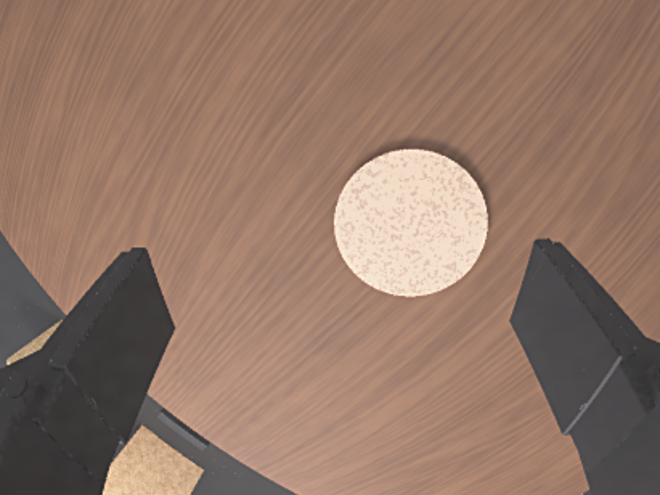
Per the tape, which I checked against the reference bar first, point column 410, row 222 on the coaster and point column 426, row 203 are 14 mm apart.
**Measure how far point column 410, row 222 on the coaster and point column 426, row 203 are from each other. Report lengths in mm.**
14 millimetres

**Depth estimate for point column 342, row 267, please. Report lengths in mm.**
About 218 millimetres

